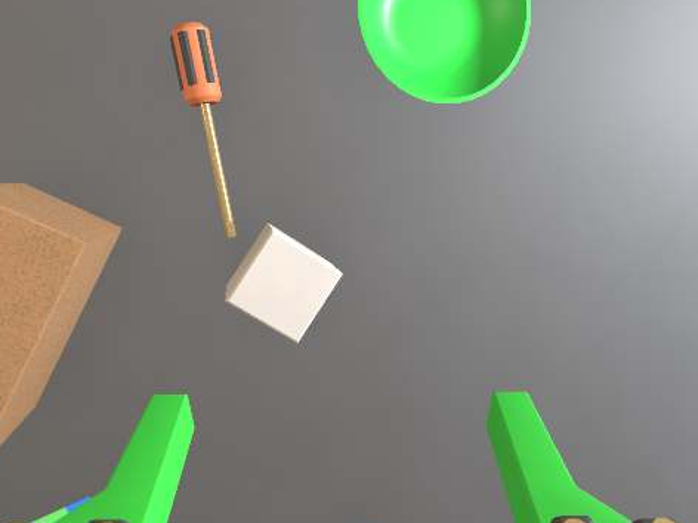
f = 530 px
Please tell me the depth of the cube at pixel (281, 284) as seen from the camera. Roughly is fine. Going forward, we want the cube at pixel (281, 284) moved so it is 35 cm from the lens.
approx. 31 cm

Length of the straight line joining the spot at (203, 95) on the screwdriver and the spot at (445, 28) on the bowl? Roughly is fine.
approx. 16 cm

